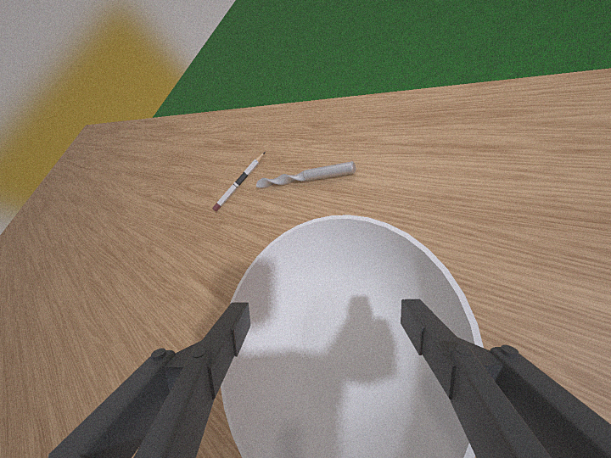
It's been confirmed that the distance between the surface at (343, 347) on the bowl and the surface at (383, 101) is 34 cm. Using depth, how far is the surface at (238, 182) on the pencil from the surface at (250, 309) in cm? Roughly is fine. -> About 25 cm
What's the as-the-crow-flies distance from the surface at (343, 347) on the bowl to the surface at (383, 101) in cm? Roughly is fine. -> 34 cm
